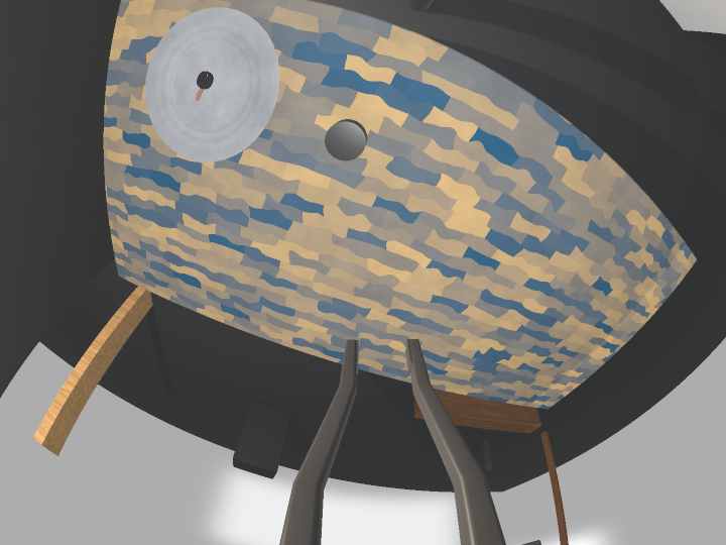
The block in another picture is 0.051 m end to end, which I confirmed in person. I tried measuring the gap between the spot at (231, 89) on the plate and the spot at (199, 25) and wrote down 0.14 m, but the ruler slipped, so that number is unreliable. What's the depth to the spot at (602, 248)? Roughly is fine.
0.41 m
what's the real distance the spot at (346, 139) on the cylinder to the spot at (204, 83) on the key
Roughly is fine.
0.22 m
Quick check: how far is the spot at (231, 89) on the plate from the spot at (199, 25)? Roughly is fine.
0.11 m
